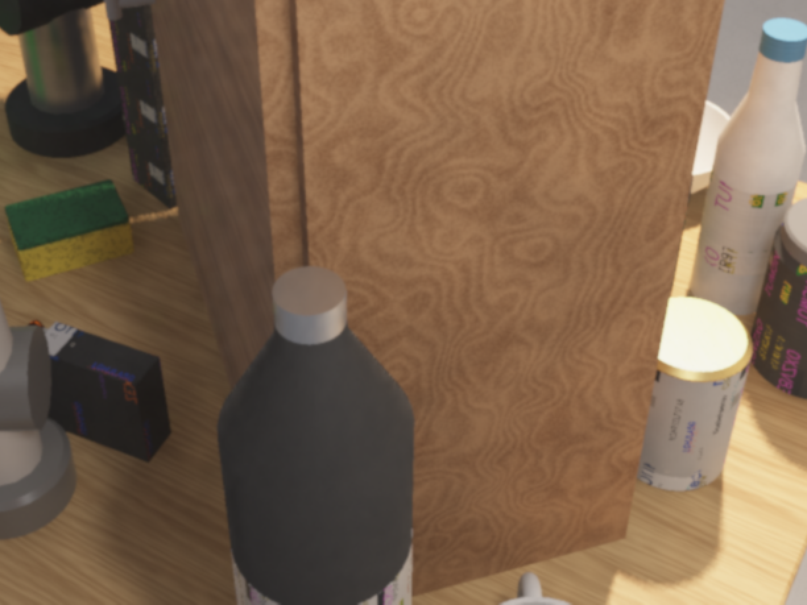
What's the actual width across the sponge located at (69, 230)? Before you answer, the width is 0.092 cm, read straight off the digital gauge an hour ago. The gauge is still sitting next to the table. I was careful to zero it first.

About 0.092 m, going by the photo. Is 0.092 cm a typo?

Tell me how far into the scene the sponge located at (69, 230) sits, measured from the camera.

0.971 m

